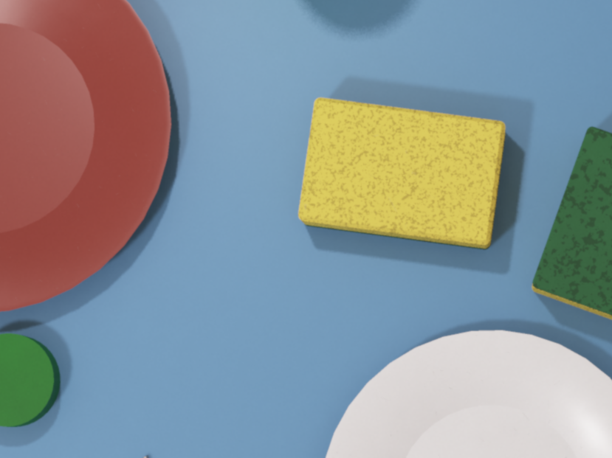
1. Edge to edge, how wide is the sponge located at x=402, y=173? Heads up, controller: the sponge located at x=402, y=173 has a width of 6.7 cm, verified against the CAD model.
The answer is 6.7 cm.
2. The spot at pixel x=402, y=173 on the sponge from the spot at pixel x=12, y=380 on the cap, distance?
I get 23.1 cm.
